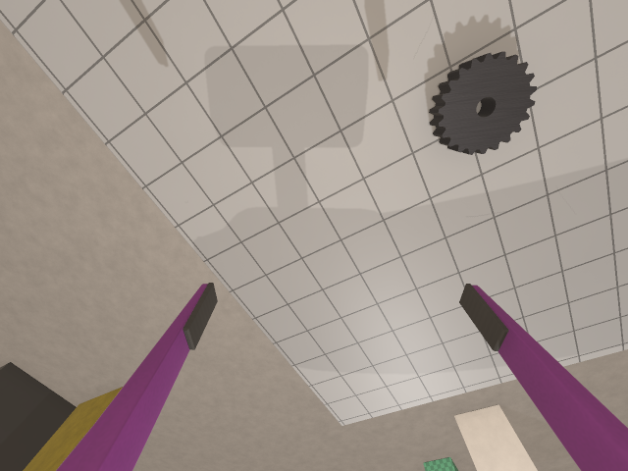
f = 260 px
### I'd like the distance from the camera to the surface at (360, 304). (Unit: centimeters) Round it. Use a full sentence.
The camera sees the surface at (360, 304) at a depth of 19 centimetres.

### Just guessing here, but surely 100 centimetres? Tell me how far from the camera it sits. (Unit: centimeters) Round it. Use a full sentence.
The range from the camera to the surface at (360, 304) is 19 centimetres.

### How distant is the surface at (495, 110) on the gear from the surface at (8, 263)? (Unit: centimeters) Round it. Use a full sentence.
The vector from the surface at (495, 110) on the gear to the surface at (8, 263) has a length of 187 centimetres.

